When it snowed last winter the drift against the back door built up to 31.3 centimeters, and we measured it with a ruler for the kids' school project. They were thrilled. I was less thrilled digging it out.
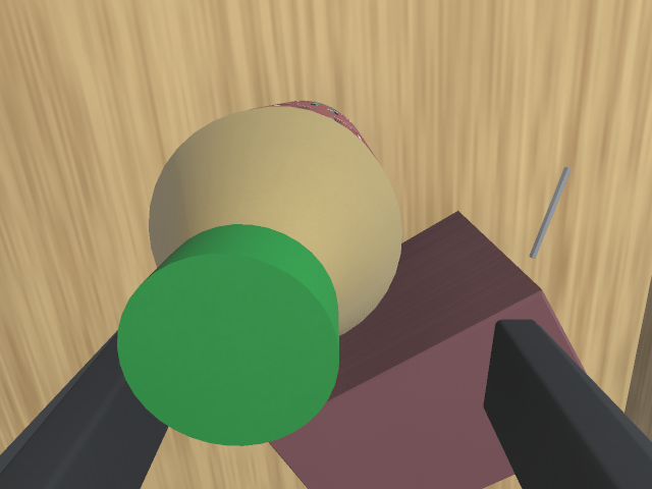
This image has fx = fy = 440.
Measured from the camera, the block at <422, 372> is 14 centimeters away.
